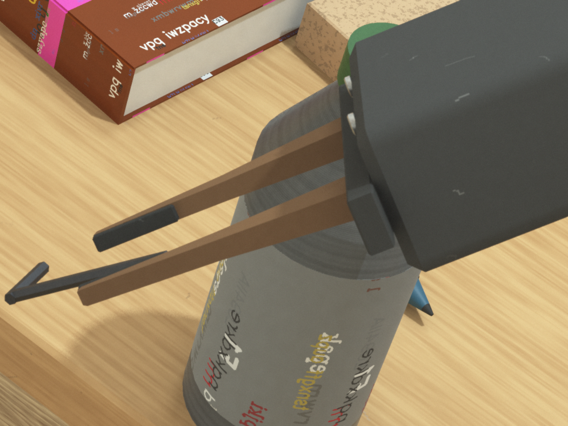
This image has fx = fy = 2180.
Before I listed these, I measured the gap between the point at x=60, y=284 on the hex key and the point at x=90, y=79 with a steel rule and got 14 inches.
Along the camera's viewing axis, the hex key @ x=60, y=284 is 19.3 inches out.
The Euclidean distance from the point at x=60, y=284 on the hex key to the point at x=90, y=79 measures 14 inches.
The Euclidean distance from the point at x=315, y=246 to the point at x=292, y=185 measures 0.8 inches.
